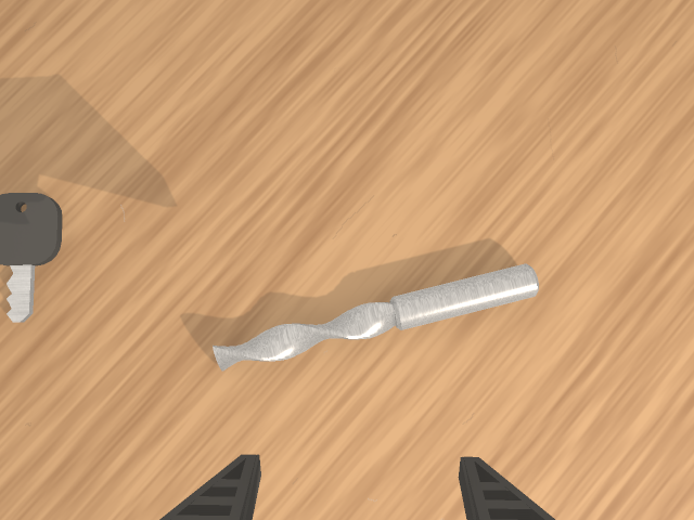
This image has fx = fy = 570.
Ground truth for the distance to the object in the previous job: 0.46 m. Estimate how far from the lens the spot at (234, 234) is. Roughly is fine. 0.21 m
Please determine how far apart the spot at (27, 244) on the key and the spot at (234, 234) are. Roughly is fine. 0.07 m
